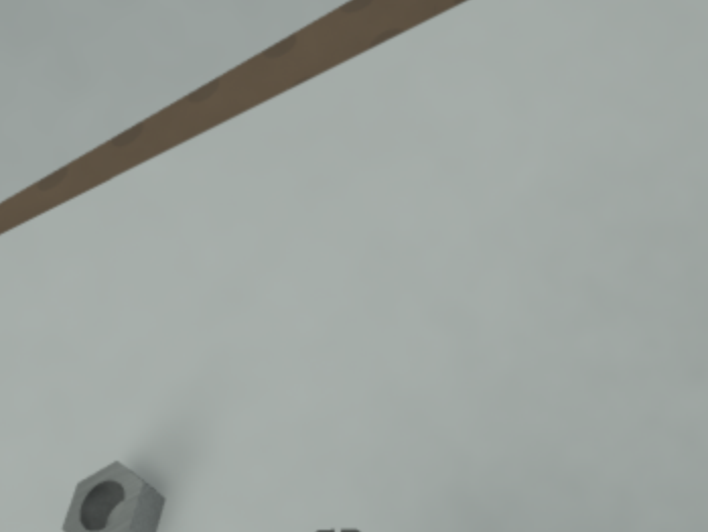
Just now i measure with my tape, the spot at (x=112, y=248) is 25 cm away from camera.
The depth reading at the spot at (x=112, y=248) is 25 cm.
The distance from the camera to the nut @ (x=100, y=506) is 19 cm.
